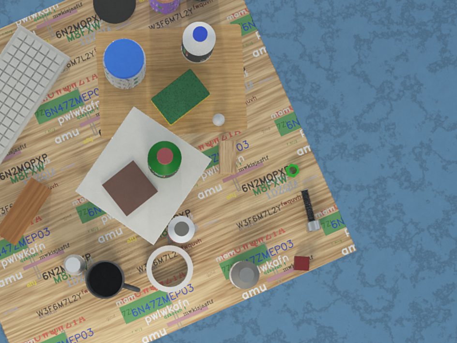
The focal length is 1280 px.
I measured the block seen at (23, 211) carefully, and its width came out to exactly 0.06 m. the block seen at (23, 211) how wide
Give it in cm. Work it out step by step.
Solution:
True size = 6.0 cm (from the question)
There's nothing to calculate: the width is 6.0 cm.
